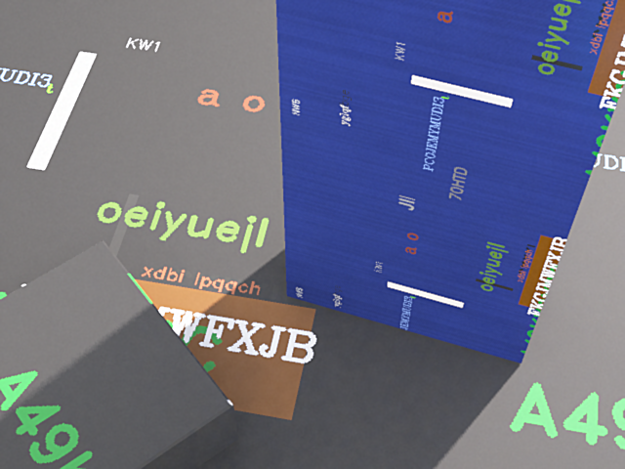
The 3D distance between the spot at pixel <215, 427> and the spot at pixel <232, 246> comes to 8.8 centimetres.
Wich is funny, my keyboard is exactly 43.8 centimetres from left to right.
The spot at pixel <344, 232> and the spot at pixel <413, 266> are 2.6 centimetres apart.
